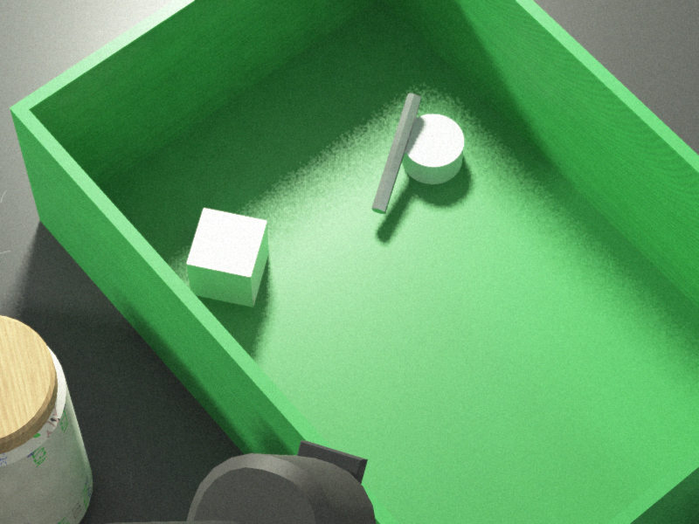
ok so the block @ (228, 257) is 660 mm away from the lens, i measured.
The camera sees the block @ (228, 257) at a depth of 660 mm.
